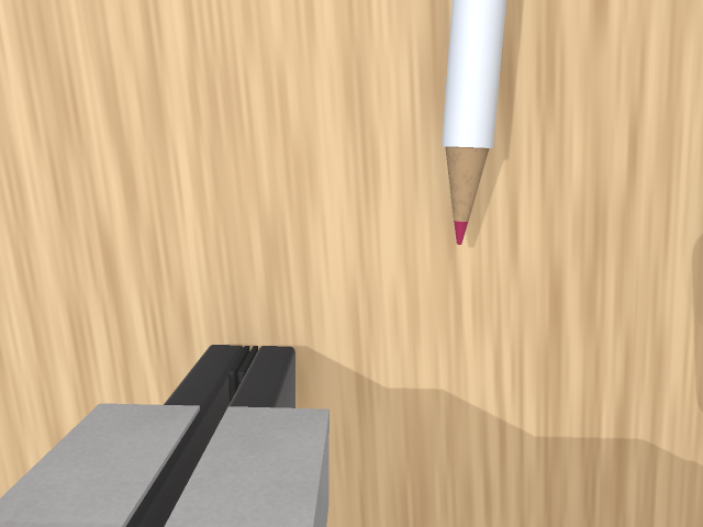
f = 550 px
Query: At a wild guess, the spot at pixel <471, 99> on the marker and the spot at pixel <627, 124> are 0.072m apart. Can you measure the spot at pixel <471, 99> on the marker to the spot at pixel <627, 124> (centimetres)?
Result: ~4.3 cm
